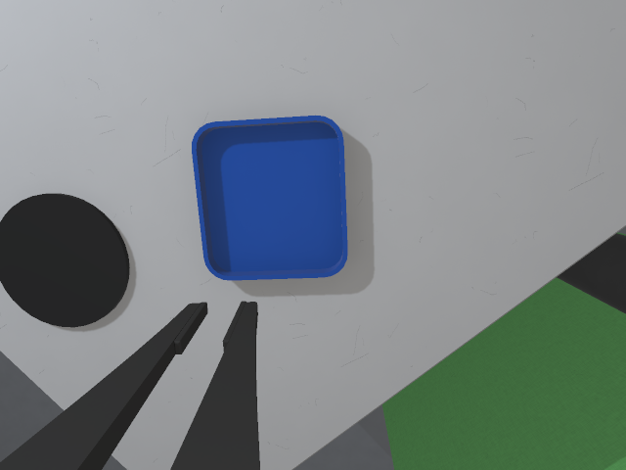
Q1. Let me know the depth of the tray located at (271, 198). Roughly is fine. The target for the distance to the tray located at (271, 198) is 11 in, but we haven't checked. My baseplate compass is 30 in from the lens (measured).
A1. 10 in

